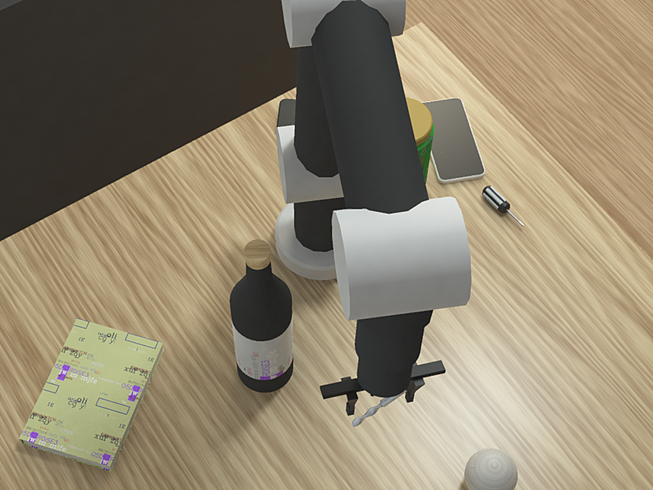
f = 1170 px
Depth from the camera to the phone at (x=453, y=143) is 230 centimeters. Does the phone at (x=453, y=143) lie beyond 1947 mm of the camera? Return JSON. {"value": true}
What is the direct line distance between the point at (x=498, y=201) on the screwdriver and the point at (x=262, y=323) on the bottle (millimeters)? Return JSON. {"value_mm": 615}
